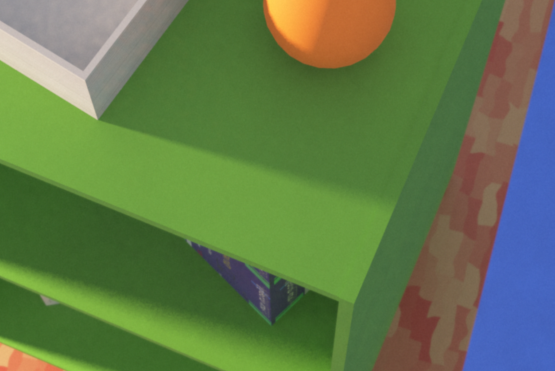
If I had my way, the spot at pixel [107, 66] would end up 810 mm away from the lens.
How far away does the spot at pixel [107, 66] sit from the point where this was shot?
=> That's 629 mm.
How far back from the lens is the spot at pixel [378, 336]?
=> 1003 mm, roughly.
